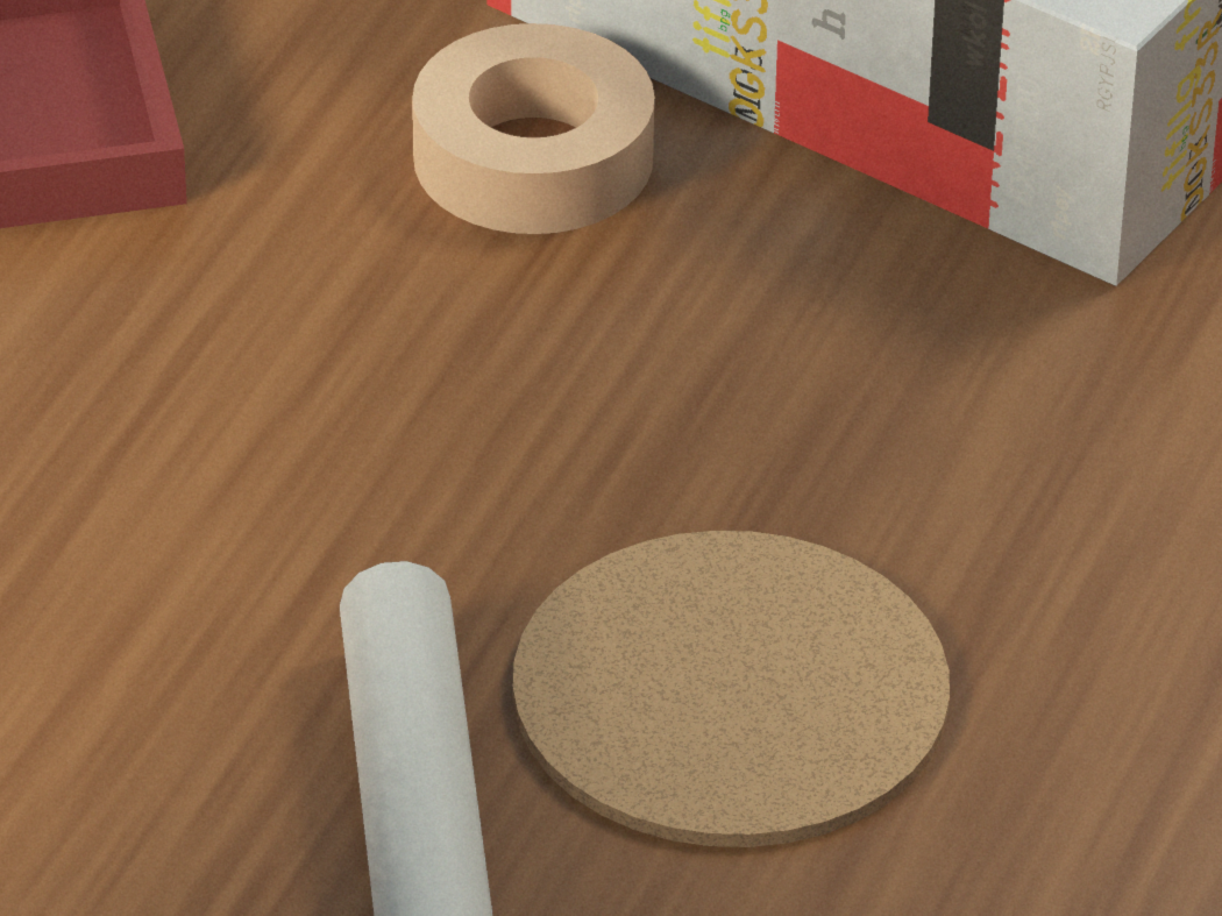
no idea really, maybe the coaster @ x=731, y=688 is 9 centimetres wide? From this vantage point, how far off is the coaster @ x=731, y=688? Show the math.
Real size ≈ 9.7 cm
Opposite edges: (513, 689), (949, 689)
Size in pixels = 949 - 513 = 436 px
Focal length ≈ 5840 px
Depth = focal length × real size / size in pixels = 5840 × 9.7 / 436 = 129.9 cm
